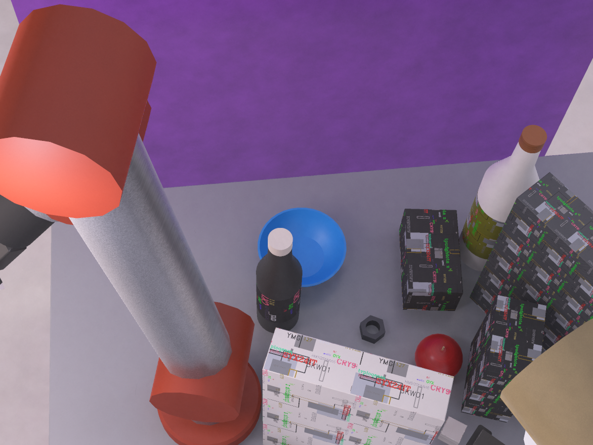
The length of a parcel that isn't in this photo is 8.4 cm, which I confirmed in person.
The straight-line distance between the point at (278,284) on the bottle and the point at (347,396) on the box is 24.1 cm.
